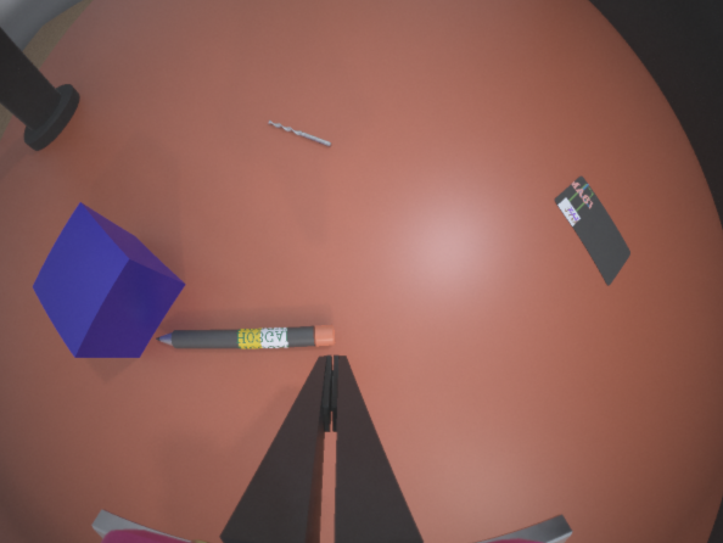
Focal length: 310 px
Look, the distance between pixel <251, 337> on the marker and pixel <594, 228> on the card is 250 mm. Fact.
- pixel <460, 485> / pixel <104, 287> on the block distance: 214 mm.
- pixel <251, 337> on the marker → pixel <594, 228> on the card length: 250 mm.
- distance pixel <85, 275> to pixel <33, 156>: 268 mm.
